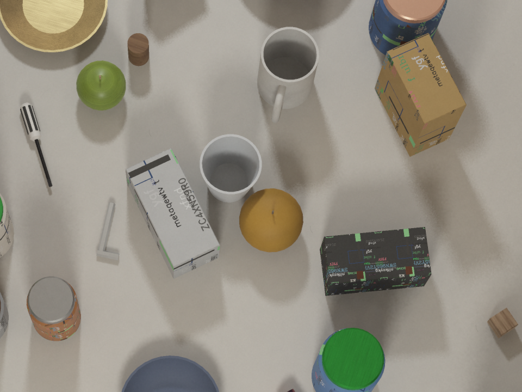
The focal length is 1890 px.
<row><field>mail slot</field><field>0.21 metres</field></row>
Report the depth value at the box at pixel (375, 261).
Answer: Approximately 2.34 metres.
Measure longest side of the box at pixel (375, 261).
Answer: Approximately 0.13 metres.
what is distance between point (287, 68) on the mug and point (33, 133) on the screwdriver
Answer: Approximately 0.34 metres.
